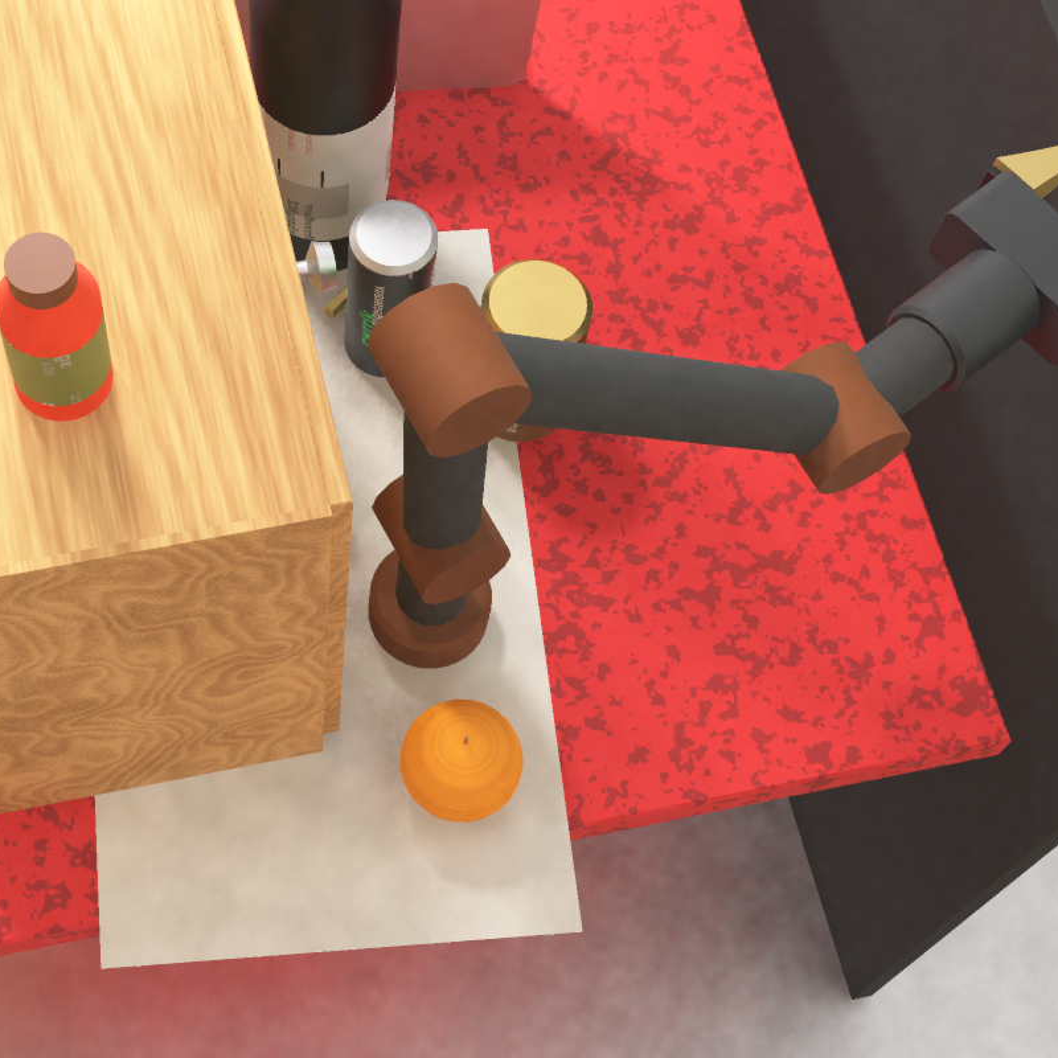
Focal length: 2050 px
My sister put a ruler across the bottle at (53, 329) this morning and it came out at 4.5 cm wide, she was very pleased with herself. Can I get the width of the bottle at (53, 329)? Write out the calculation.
Real size ≈ 4.5 cm (from the question)
Answer: 4.5 cm
